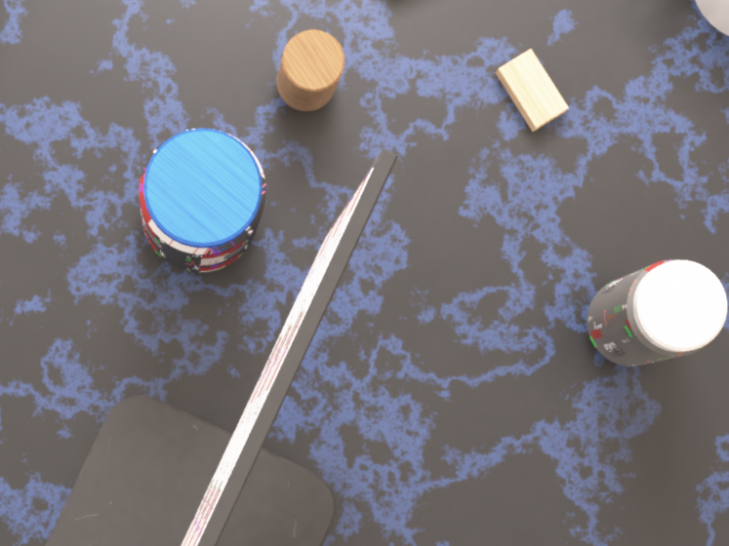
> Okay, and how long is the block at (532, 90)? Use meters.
0.05 metres
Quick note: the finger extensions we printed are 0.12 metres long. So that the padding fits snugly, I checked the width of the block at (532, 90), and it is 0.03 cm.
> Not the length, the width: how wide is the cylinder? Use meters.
0.04 metres
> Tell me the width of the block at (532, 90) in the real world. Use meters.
I think there's been a mix-up: it looks like 0.03 metres, not 0.03 cm.
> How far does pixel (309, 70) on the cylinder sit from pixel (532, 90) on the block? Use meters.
0.17 metres
